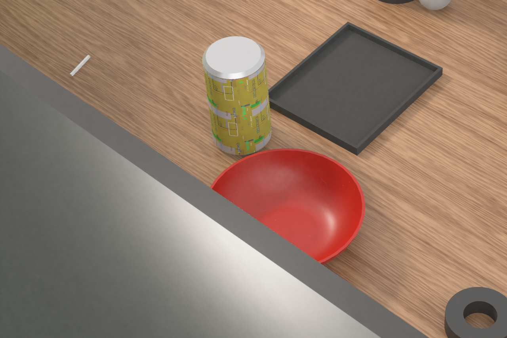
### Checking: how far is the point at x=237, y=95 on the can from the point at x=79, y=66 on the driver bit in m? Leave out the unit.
0.27

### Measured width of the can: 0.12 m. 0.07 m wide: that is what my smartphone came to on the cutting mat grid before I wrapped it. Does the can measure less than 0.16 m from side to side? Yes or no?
yes

